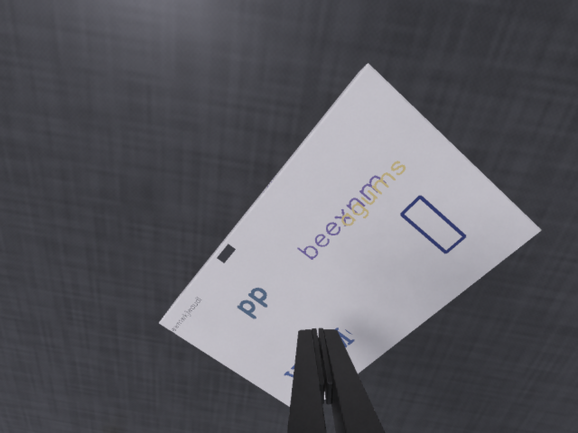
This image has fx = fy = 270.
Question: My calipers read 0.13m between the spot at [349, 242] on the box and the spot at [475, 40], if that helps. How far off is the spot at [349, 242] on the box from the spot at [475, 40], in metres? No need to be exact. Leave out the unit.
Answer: 0.13

